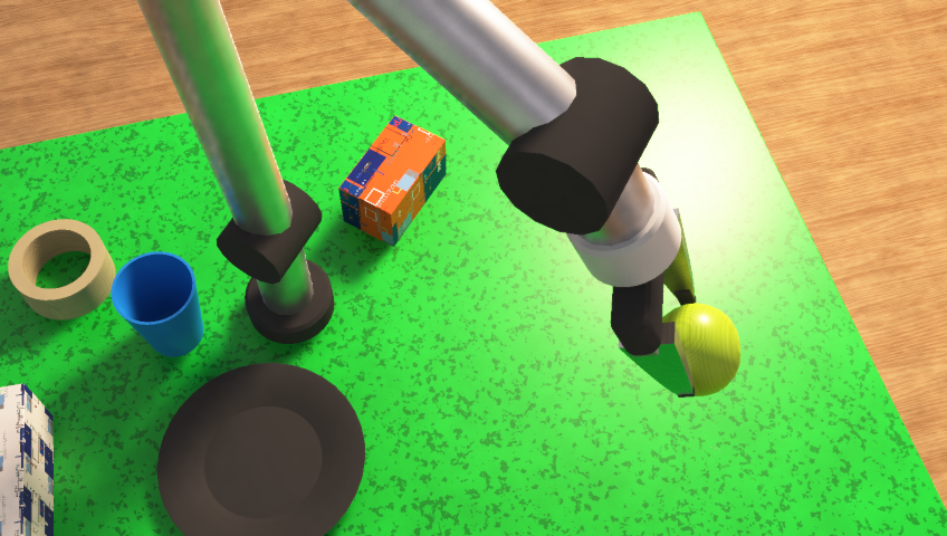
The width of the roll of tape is 10.1 cm.
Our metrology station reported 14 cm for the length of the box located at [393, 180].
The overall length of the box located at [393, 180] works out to 14 cm.
